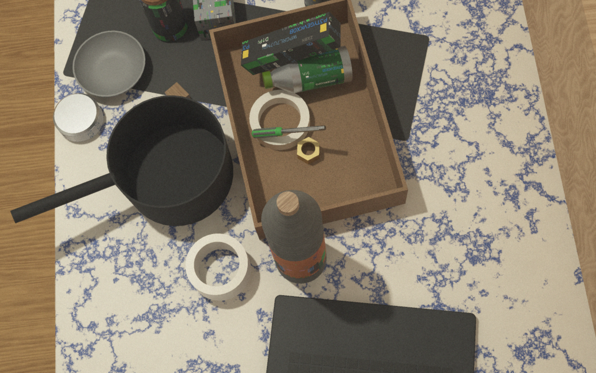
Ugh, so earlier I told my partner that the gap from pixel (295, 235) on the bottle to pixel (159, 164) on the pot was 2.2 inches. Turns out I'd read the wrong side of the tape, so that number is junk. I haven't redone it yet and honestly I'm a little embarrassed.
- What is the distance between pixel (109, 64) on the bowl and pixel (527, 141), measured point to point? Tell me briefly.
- roughly 30.7 inches
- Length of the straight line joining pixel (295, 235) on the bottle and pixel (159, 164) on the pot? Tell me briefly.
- roughly 16.4 inches
